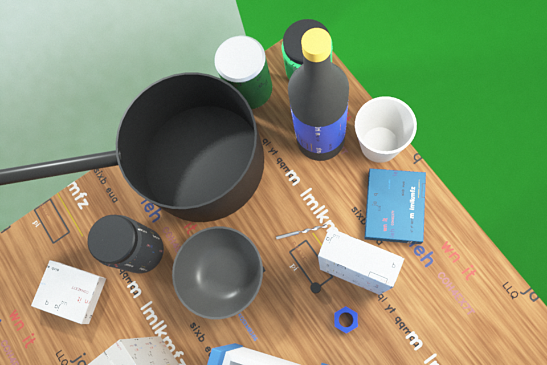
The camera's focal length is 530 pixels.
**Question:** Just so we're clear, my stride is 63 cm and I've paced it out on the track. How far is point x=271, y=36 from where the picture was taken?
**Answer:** The depth is 185 cm.

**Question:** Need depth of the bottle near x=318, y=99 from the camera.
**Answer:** The camera is 63 cm from the bottle near x=318, y=99.

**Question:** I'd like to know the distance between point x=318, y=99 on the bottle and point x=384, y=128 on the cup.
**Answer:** It's about 23 cm.

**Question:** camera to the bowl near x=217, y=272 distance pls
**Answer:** Its depth is about 80 cm.

